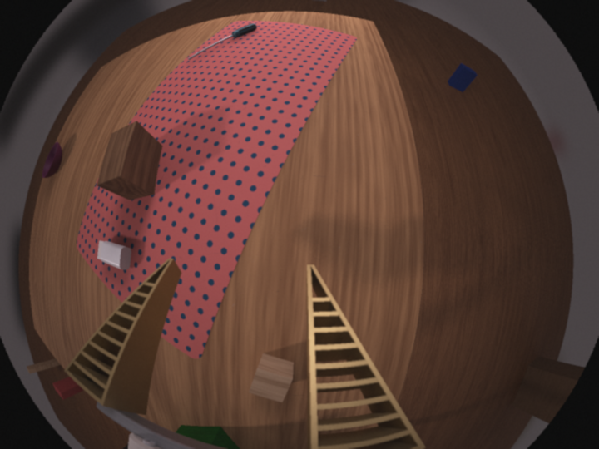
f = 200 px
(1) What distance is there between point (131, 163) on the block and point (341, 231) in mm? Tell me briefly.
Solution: Around 193 millimeters.
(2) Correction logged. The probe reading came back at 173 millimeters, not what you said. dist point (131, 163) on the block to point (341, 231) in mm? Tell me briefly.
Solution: The answer is 173 millimeters.
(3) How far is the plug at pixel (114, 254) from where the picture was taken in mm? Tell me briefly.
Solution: The depth is 121 millimeters.
